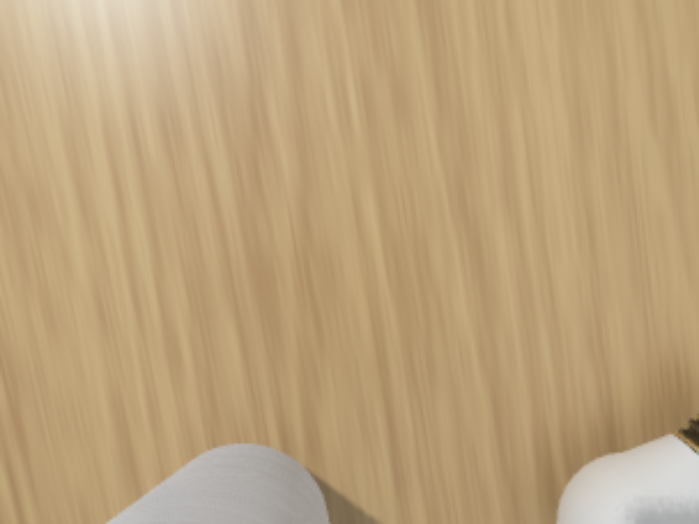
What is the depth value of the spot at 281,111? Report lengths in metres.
0.21
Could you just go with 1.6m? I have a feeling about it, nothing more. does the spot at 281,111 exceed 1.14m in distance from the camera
nope
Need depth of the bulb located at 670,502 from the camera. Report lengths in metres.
0.17
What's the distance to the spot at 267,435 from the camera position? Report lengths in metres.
0.22
